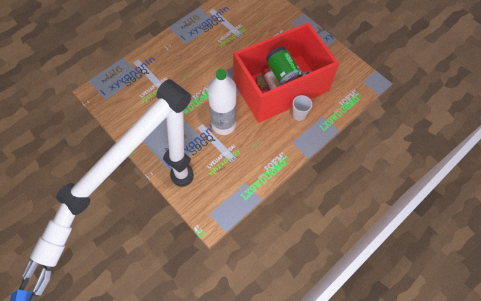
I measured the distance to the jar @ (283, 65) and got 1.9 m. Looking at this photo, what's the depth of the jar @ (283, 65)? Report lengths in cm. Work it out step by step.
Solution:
Depth ≈ 190.0 cm (as stated)
So the depth is 190.0 cm.
